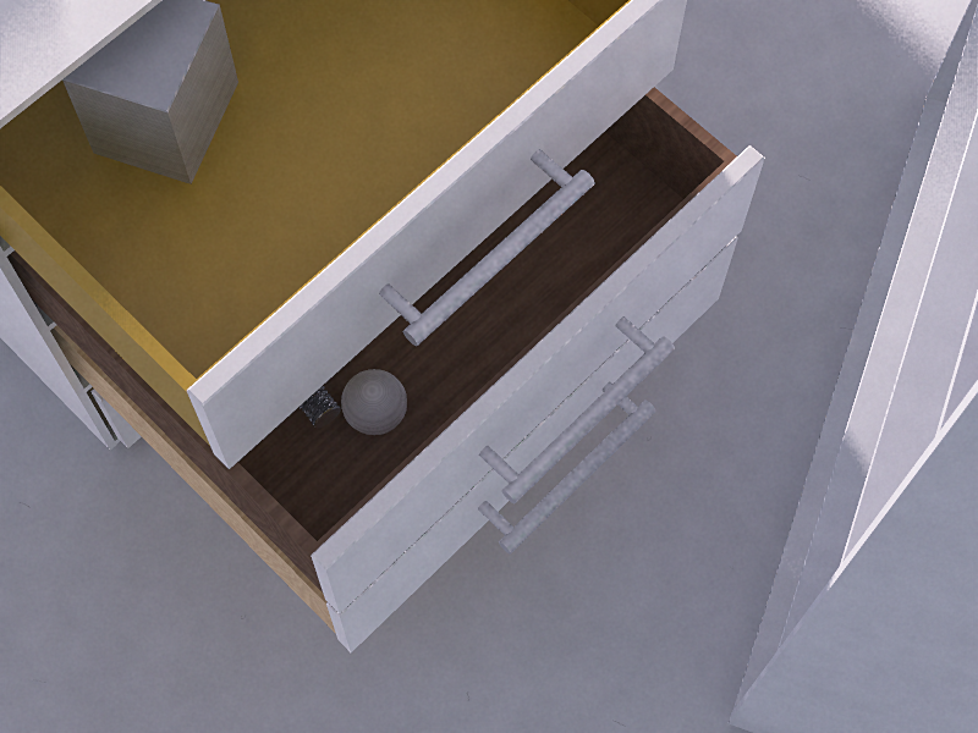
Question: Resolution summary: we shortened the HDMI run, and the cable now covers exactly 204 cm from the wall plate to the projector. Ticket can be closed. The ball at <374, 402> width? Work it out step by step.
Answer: Distance ≈ 103.0 cm
Edges: (341, 401), (406, 401)
Span in the image = 406 − 341 = 65 px
Focal length ≈ 1730 px
Actual span = distance × span in the image / focal length = 103.0 × 65 / 1730 = 3.9 cm
